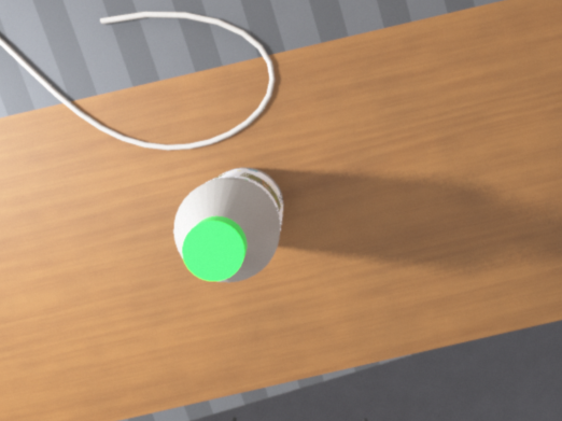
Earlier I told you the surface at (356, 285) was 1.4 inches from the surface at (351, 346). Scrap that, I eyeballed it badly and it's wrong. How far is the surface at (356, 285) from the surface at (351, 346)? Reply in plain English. Taking depth into account, the surface at (356, 285) and the surface at (351, 346) are 2.1 inches apart.
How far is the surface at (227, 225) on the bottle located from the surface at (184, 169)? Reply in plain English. From the surface at (227, 225) on the bottle to the surface at (184, 169) it is 6.2 inches.
